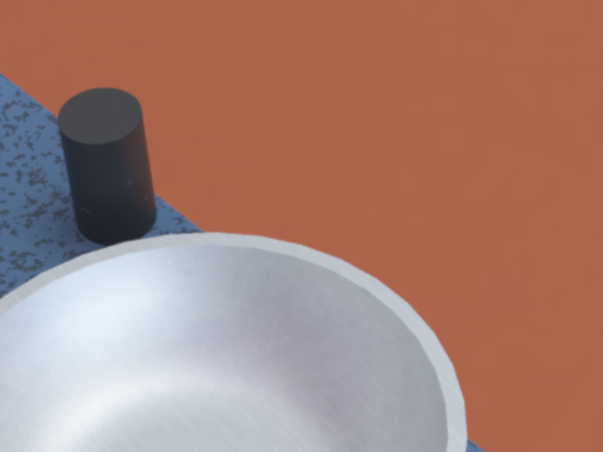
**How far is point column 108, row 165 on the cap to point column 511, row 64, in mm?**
about 1008 mm

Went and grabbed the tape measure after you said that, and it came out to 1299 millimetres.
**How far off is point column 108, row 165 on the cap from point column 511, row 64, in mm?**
1299 mm

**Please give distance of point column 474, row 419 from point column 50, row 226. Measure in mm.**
about 1007 mm

